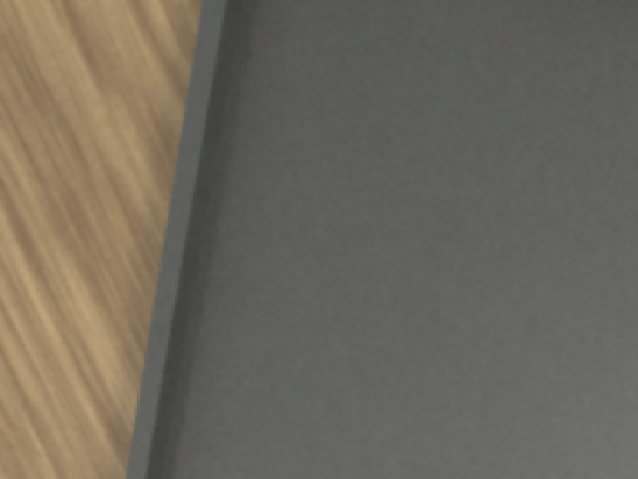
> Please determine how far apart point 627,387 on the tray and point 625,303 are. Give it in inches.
0.5 in
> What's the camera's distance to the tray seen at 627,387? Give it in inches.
5.8 in
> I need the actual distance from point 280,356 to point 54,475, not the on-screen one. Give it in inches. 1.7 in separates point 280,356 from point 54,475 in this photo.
1.7 in
